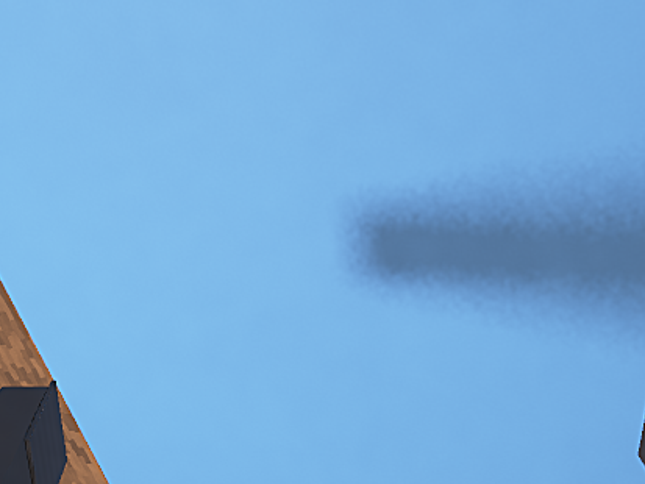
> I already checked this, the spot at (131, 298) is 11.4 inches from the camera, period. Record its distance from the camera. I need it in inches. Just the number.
11.4
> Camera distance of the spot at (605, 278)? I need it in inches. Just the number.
9.4
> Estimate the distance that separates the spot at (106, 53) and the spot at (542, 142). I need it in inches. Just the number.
4.9
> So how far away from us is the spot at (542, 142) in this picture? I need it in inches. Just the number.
8.9
